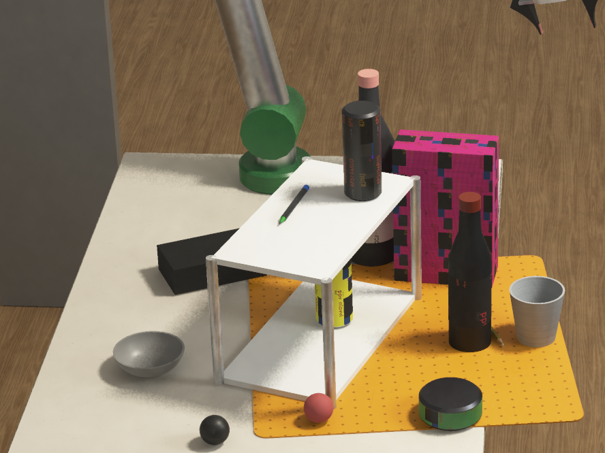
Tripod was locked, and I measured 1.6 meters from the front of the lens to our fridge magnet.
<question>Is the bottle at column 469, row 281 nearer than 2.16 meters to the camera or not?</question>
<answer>no</answer>
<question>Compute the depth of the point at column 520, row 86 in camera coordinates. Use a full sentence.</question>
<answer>The point at column 520, row 86 is at a depth of 5.98 meters.</answer>
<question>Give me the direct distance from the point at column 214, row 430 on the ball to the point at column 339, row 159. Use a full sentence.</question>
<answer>Taking depth into account, the point at column 214, row 430 on the ball and the point at column 339, row 159 are 0.84 meters apart.</answer>
